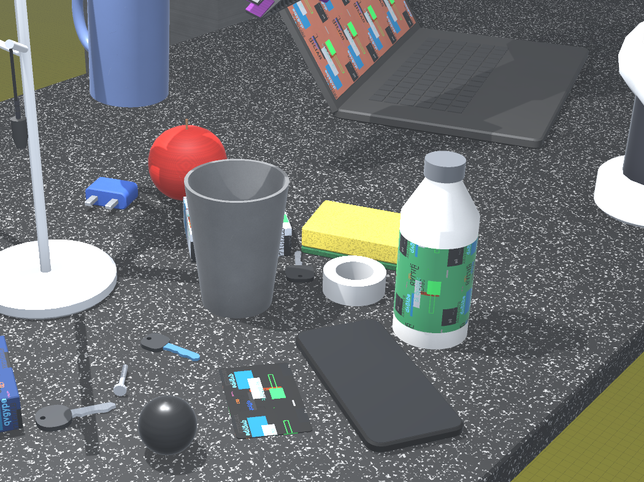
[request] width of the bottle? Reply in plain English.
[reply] Approximately 0.058 m.
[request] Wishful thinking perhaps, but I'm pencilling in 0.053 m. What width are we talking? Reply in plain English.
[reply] 0.058 m, roughly.
